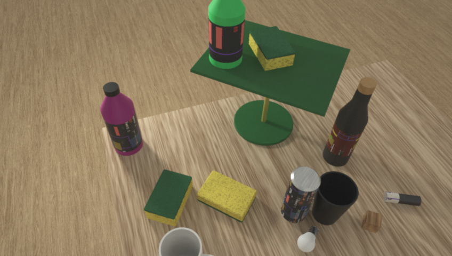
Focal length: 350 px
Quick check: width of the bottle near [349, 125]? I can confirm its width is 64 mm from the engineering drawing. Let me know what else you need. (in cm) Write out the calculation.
Actual size ≈ 6.4 cm (given)
There's nothing to calculate: the width is 6.4 cm.
